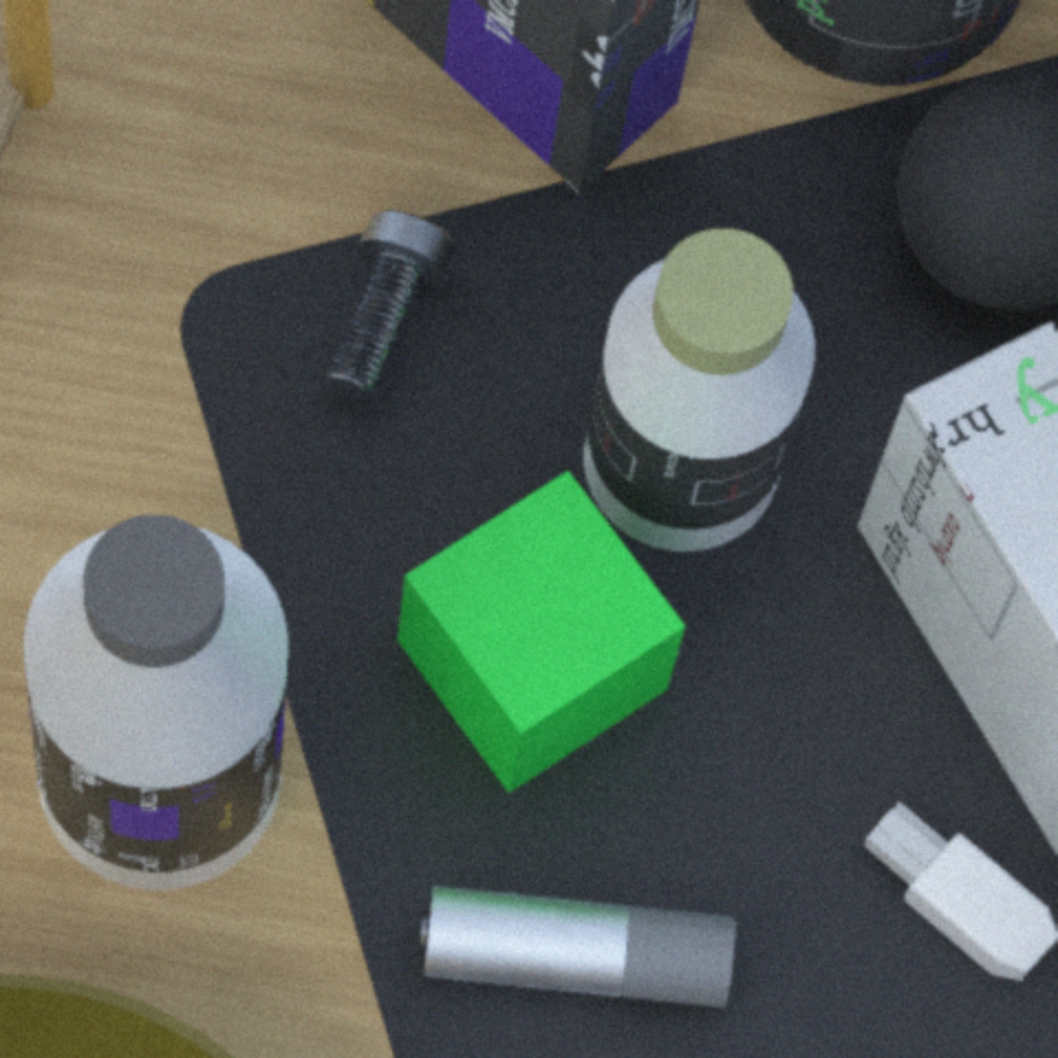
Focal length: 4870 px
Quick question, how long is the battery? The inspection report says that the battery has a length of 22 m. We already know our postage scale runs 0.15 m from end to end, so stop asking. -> About 0.071 m, going by the photo. Is 22 m a typo?
